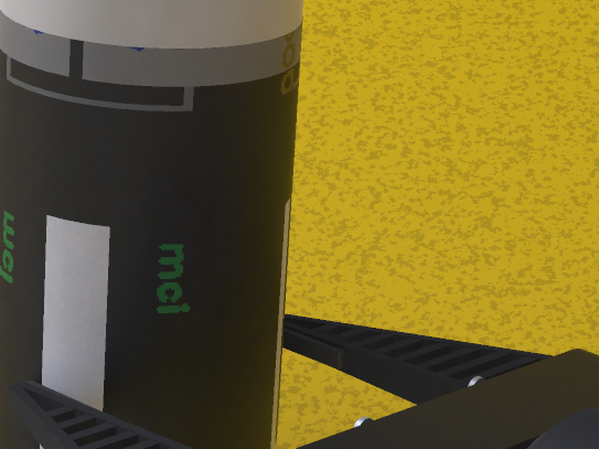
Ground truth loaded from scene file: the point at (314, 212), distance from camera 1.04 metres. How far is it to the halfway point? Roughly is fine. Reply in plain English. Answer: Going by the figure you gave, it's 0.52 metres.
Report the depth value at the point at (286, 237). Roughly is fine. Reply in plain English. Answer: The distance from the camera to the point at (286, 237) is 0.72 metres.
